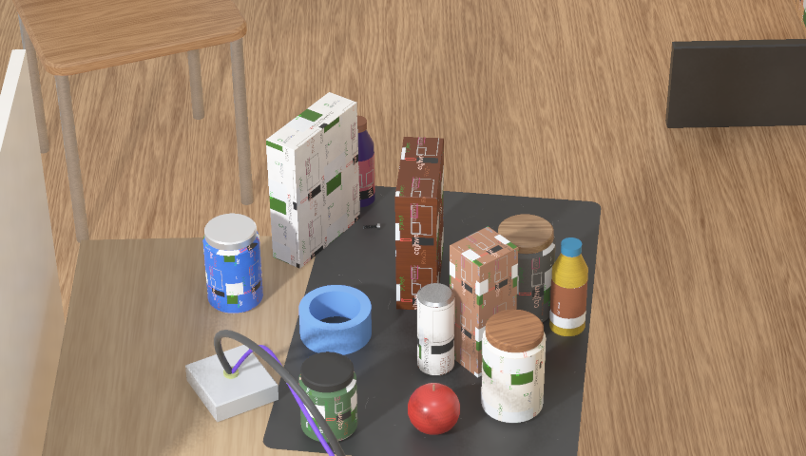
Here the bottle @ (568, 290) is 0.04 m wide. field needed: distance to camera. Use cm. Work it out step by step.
Physical size ≈ 4.0 cm (your figure)
Edges: (552, 286), (587, 287)
Size in pixels = √((587 - 552)² + (287 - 286)²) = 35 px
Focal length ≈ 1960 px
Depth = focal length × physical size / size in pixels = 1960 × 4.0 / 35 = 224.0 cm
